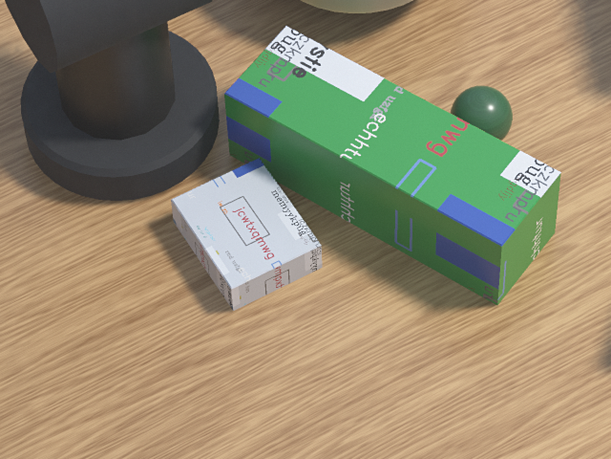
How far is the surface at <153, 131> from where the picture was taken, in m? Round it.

1.6

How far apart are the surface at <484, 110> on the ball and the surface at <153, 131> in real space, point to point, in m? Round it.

0.2

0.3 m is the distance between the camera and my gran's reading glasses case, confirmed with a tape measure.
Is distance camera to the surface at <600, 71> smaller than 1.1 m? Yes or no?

No

